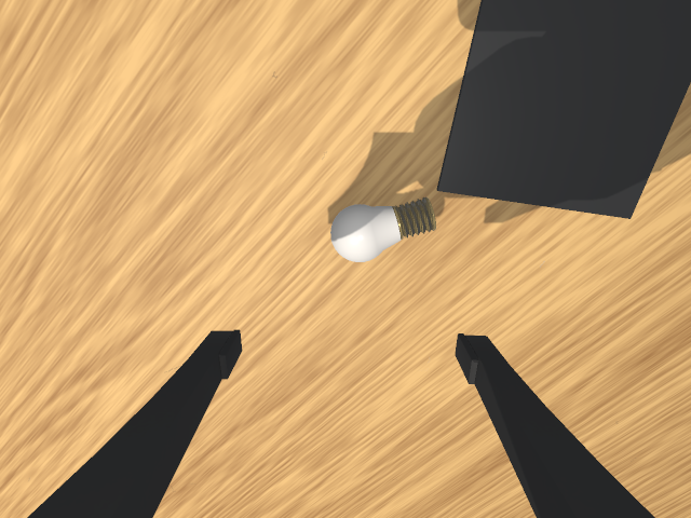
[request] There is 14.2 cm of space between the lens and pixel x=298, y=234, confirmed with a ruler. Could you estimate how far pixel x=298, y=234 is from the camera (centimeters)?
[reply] 14.2
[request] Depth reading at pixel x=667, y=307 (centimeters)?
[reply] 15.8
